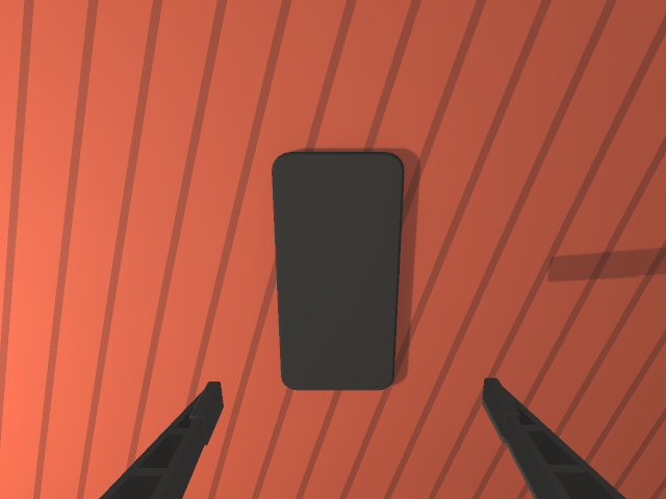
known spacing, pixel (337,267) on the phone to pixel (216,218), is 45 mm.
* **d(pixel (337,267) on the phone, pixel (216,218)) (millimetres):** 45
